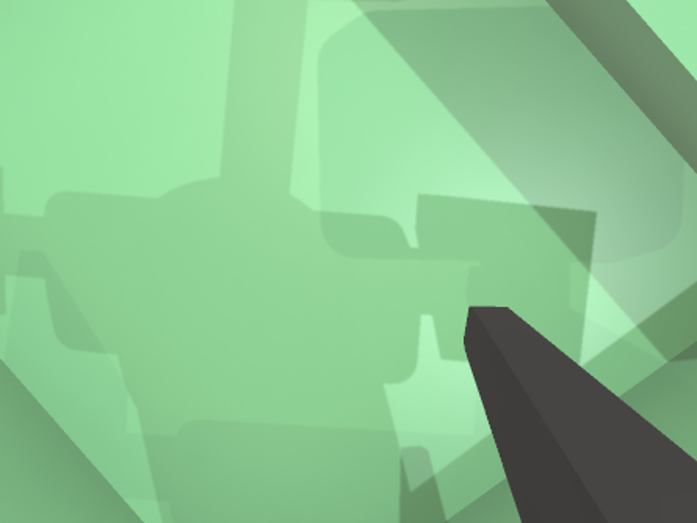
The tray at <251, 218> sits 190 millimeters from the camera.
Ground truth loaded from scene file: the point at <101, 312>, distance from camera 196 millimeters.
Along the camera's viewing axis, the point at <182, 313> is 195 millimeters out.
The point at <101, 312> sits 196 millimeters from the camera.
